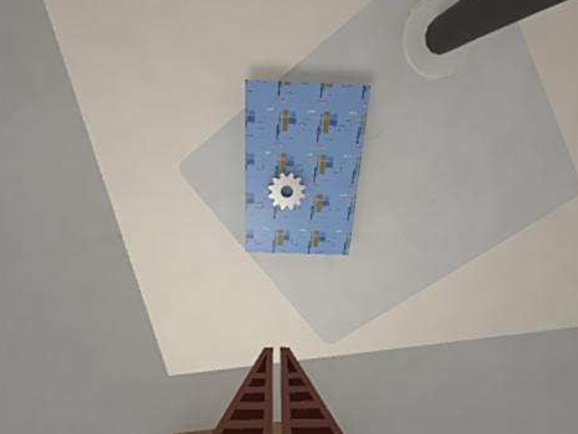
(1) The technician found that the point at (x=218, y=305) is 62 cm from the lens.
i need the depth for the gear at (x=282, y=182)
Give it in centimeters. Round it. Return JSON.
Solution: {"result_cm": 50}
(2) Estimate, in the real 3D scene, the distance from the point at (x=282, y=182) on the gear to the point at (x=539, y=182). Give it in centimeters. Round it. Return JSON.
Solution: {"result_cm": 49}
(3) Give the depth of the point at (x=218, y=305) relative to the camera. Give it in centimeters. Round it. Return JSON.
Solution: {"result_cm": 62}
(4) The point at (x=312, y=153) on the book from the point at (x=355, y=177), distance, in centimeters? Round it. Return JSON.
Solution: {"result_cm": 9}
